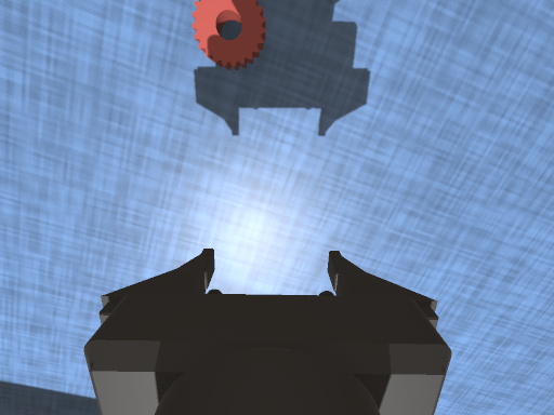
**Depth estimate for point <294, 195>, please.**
22.4 cm

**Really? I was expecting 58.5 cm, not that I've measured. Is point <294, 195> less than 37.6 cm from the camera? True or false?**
True

